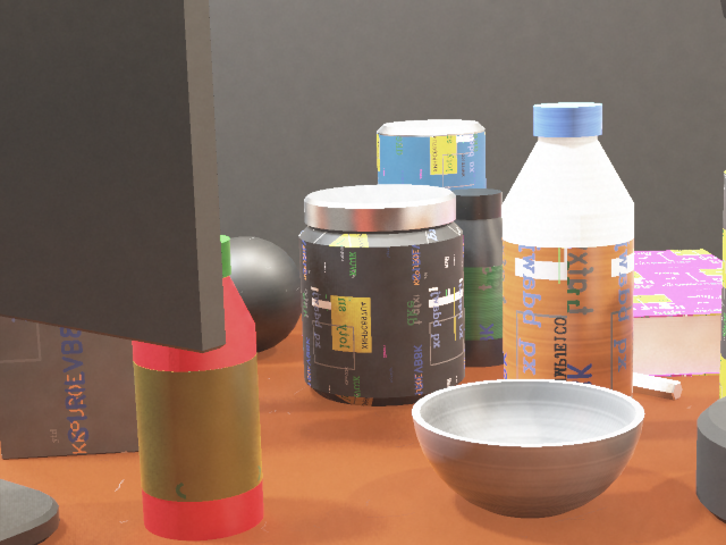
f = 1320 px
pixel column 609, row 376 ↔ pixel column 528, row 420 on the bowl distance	0.055 m.
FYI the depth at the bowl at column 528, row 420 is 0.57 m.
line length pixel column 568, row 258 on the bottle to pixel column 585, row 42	0.692 m.
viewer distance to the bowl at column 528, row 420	0.57 m.
